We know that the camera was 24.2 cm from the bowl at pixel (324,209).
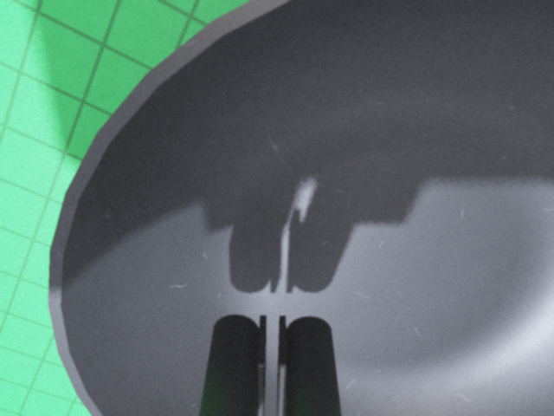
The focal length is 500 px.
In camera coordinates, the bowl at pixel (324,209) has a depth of 24.2 cm.
